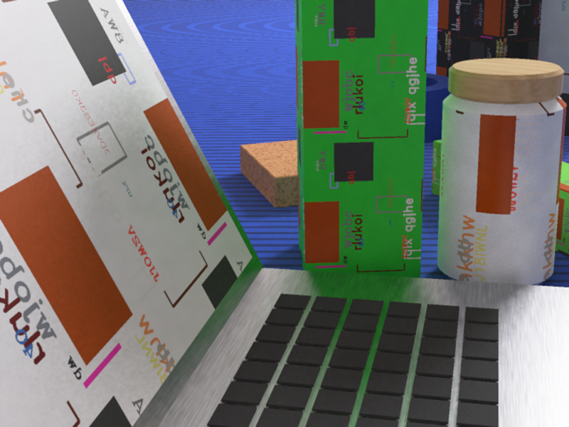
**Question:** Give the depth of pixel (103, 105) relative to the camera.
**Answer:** About 0.416 meters

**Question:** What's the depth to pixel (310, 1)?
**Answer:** About 0.466 meters

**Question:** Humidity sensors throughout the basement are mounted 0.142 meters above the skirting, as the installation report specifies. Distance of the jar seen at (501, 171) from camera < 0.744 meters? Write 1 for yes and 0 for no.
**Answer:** 1

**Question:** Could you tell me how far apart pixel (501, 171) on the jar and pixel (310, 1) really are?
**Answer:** About 0.133 meters

